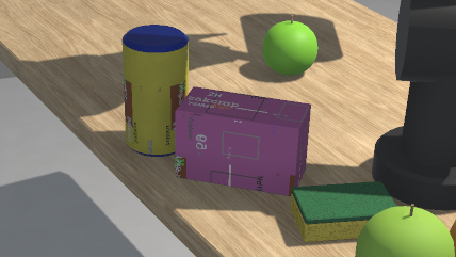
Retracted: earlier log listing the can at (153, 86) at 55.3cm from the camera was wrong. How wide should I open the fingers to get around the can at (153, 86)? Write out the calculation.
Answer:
Distance ≈ 93.1 cm
Edges: (124, 90), (188, 90)
Span in pixels = 188 - 124 = 64 px
Focal length ≈ 920 px
Physical span = distance * span in pixels / focal length = 93.1 * 64 / 920 = 6.5 cm
